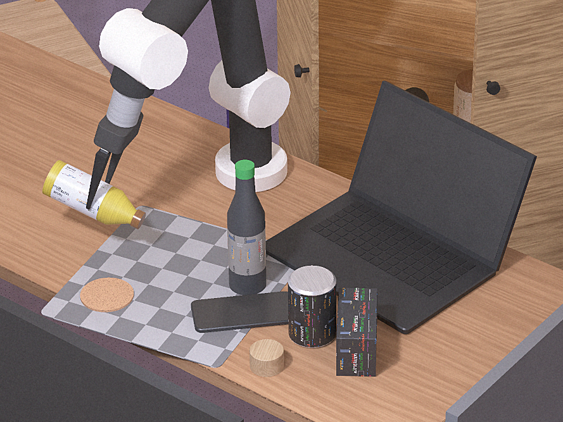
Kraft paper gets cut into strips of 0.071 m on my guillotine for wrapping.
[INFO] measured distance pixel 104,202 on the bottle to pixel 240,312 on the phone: 0.29 m
